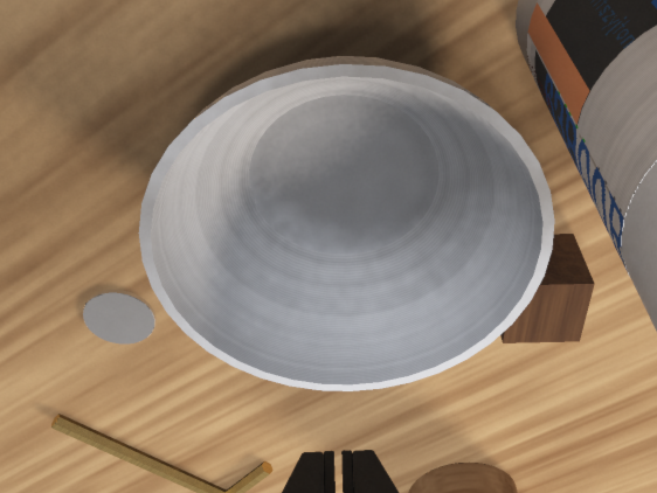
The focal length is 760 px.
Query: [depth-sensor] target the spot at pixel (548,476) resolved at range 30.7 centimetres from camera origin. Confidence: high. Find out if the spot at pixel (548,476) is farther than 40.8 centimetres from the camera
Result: nope
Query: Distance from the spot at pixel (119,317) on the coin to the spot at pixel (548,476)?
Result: approximately 18.2 centimetres
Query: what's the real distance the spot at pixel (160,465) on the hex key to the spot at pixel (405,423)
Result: approximately 9.6 centimetres
